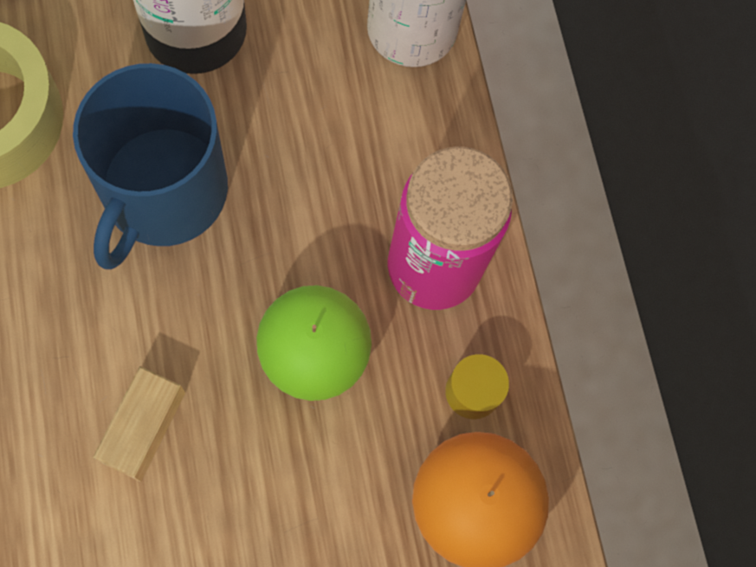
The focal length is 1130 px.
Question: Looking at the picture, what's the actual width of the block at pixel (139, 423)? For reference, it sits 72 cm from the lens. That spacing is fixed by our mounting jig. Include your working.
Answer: Distance ≈ 72.0 cm (your figure)
Edges: (116, 411), (163, 435)
Apparent size = √((163 − 116)² + (435 − 411)²) = 53 px
Physical size = distance × apparent size ÷ focal length = 72.0 × 53 ÷ 1130 = 3.4 cm
